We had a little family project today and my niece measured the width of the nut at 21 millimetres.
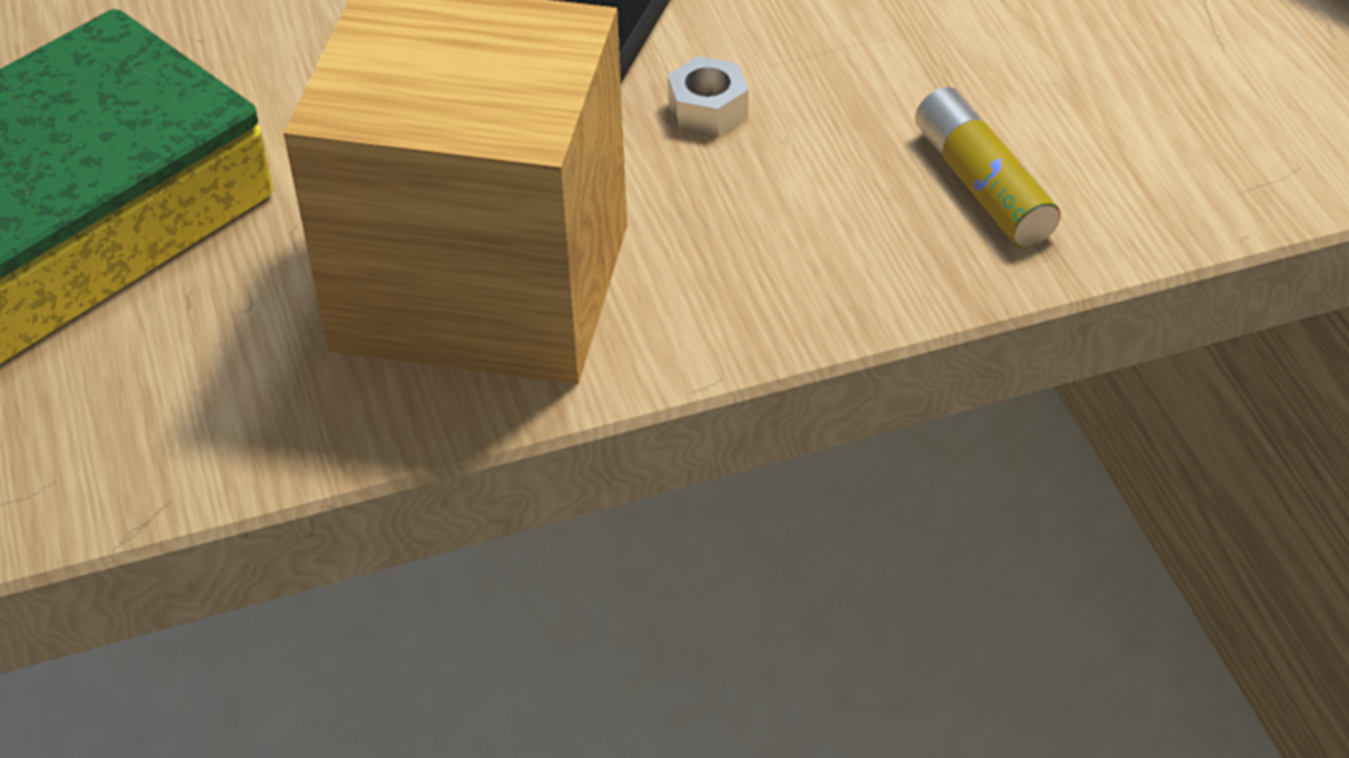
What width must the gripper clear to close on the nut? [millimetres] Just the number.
21
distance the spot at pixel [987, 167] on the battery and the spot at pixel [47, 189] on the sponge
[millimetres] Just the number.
232
